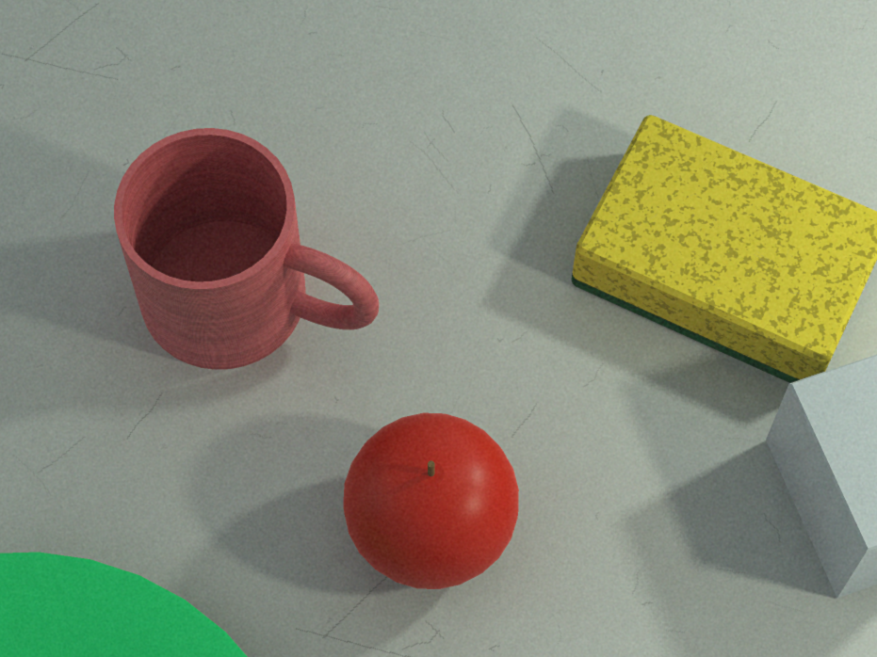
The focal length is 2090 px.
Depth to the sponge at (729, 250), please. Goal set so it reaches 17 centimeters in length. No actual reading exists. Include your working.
True size ≈ 10.9 cm
Opposite edges: (603, 193), (854, 306)
Size in pixels = √((854 − 603)² + (306 − 193)²) = 275 px
Depth = focal length × true size ÷ size in pixels = 2090 × 10.9 ÷ 275 = 82.8 cm
